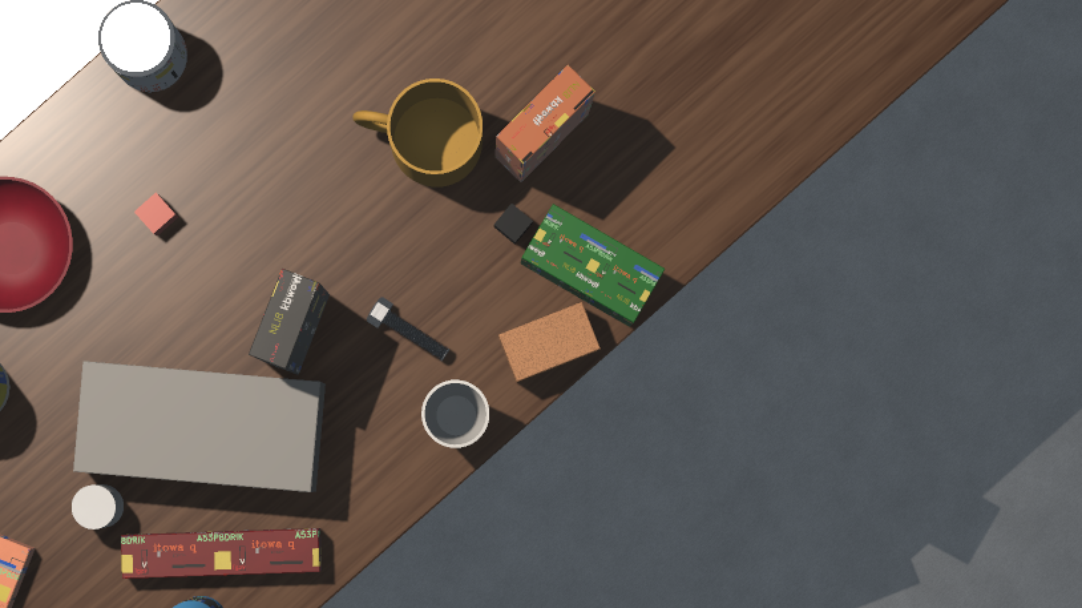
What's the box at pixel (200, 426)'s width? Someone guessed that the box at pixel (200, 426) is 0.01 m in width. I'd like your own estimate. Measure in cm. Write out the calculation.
Depth ≈ 242.2 cm
Endpoints: (194, 480), (204, 372)
Size in pixels = √((204 − 194)² + (480 − 372)²) = 108 px
Focal length ≈ 2510 px
Physical size = depth × size in pixels ÷ focal length = 242.2 × 108 ÷ 2510 = 10.4 cm
